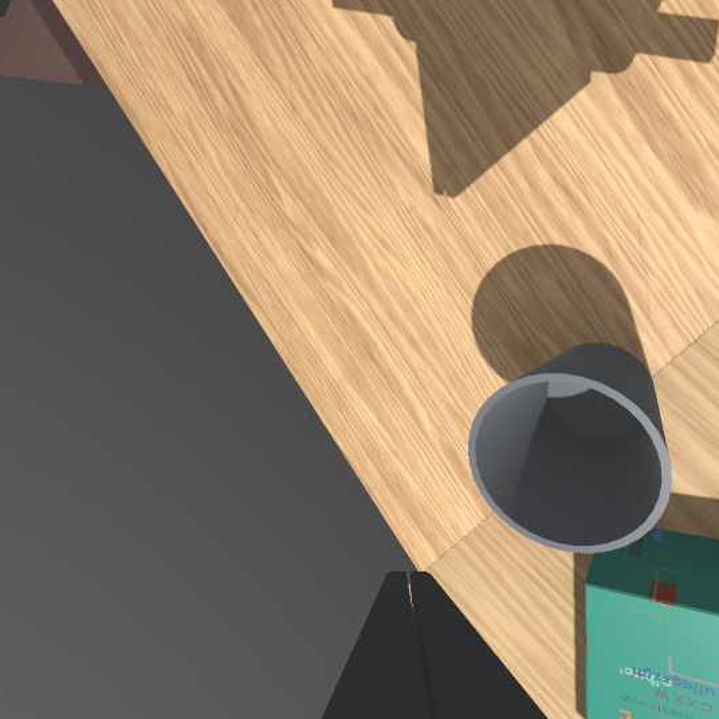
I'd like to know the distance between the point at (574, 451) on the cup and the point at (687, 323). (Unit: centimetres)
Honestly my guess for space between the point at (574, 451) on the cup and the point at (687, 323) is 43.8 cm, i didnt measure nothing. 7.4 cm.
